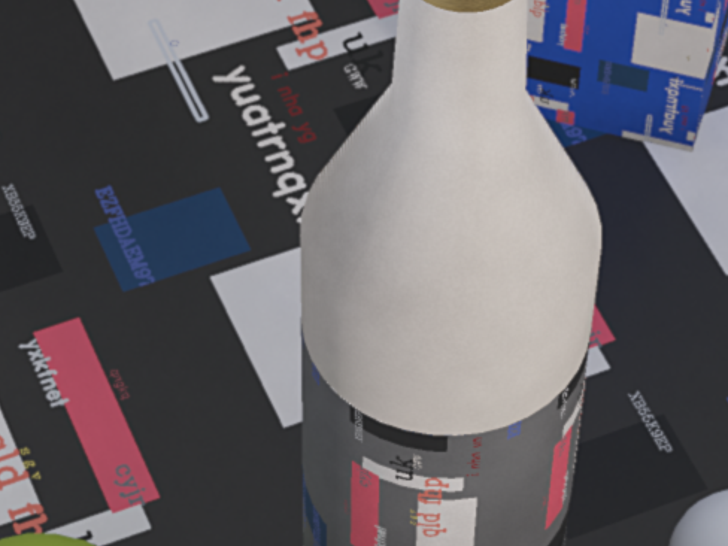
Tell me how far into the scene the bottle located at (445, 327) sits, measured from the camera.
0.704m
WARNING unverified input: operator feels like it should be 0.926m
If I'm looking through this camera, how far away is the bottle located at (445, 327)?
0.704m
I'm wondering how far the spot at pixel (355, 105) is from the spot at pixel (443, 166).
0.319m
